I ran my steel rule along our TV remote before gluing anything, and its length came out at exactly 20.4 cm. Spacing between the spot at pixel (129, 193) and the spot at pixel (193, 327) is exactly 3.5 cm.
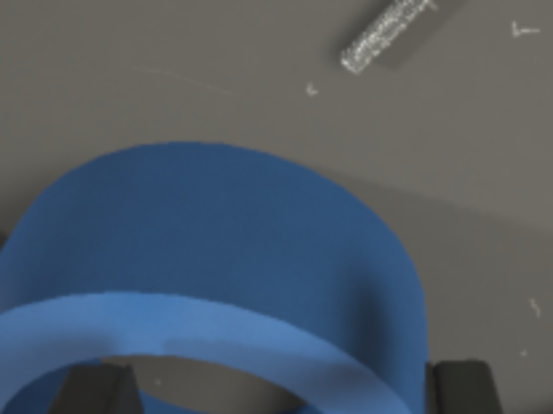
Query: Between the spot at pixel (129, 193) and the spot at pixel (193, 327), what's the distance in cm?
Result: It comes to 3.5 cm.
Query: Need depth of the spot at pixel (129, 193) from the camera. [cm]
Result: Depth: 15.5 cm.
